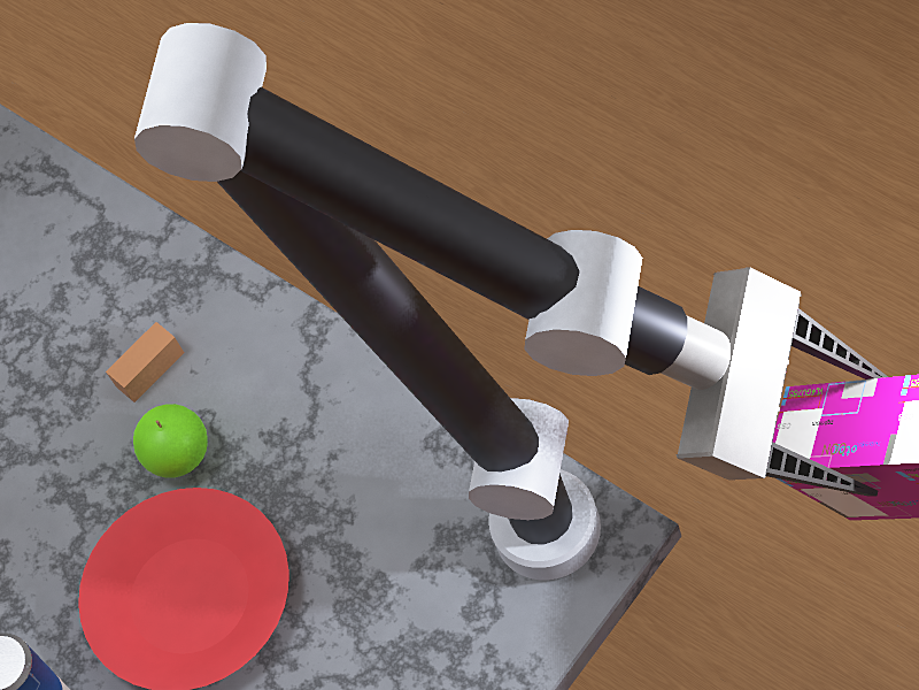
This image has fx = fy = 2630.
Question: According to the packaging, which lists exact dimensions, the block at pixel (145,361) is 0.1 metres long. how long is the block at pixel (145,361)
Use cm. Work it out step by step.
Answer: True size = 10.0 cm (as stated)
So the length is 10.0 cm.
